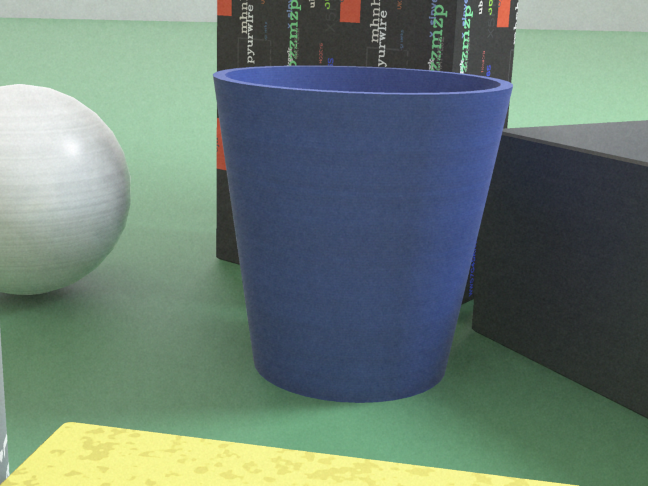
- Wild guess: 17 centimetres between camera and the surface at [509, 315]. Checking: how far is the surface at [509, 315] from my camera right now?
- 26.1 centimetres
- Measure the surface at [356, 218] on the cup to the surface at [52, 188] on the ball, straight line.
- 10.3 centimetres
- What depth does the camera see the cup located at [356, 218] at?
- 20.5 centimetres
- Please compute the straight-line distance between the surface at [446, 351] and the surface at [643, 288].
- 5.1 centimetres
